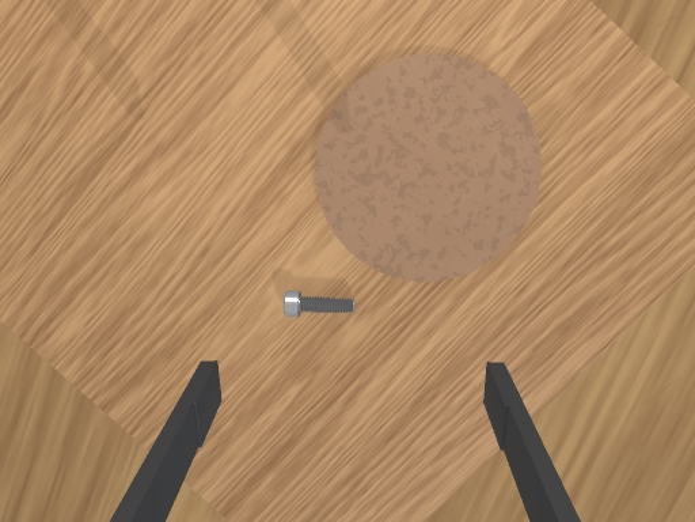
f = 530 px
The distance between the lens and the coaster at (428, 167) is 9 inches.
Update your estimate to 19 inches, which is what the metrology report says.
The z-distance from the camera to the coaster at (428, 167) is 19 inches.
